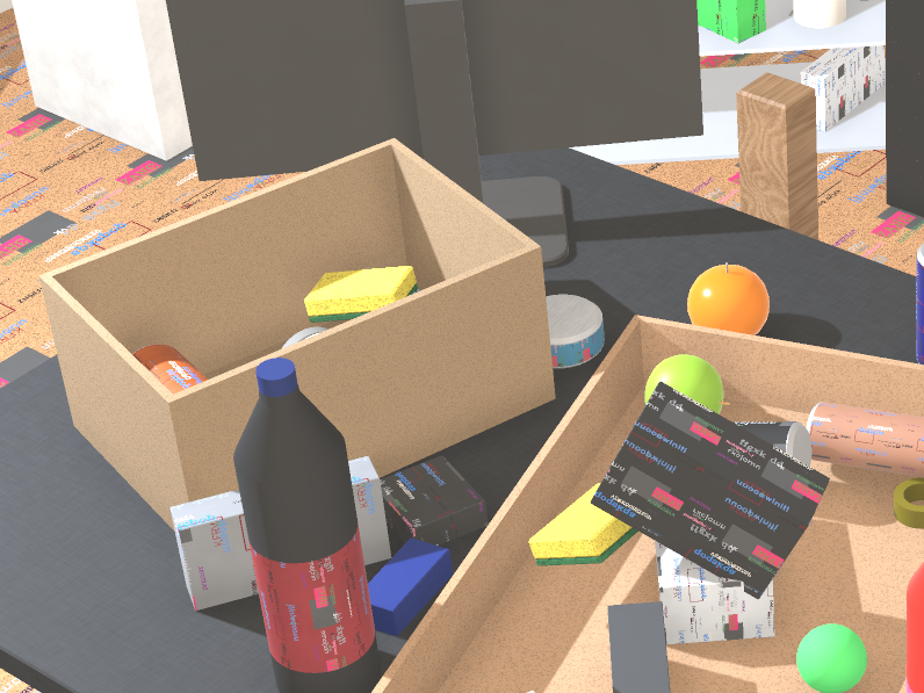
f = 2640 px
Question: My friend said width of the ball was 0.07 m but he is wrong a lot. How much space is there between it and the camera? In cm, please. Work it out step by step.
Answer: Real size ~ 5.5 cm
Opposite edges: (807, 683), (856, 634)
Size in the image = sqrt((856 - 807)**2 + (683 - 634)**2) = 69 px
Depth = focal length * real size / size in the image = 2640 * 5.5 / 69 = 210.4 cm
